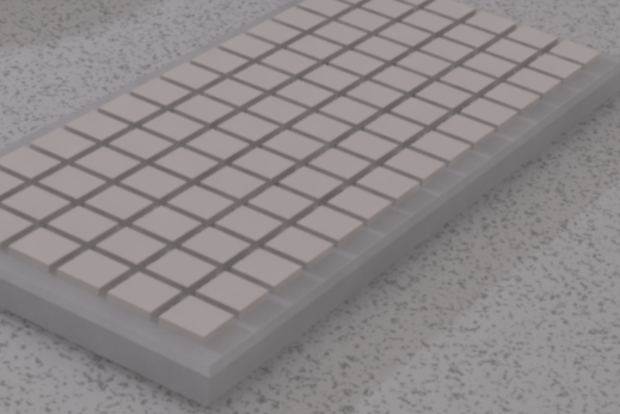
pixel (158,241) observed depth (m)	0.595
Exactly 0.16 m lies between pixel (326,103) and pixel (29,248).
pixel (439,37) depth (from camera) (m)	0.763
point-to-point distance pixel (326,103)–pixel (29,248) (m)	0.16
